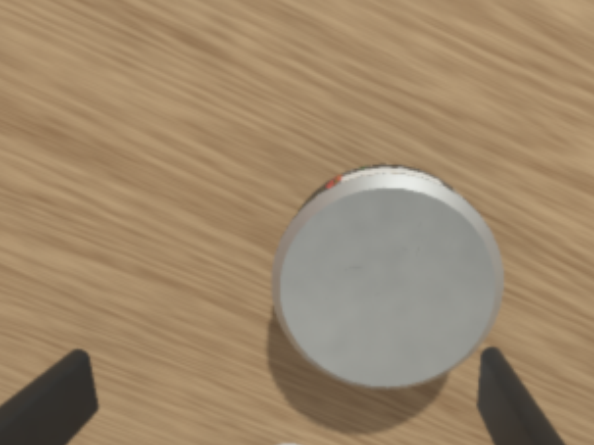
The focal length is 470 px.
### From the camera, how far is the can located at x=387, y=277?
Approx. 6.3in.

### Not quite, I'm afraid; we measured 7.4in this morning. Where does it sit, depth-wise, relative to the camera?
7.4in.

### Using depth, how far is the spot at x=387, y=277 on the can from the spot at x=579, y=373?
Approx. 5.2in.

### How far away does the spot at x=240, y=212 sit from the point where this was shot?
Approx. 9.2in.

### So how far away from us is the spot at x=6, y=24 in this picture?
Approx. 9.1in.

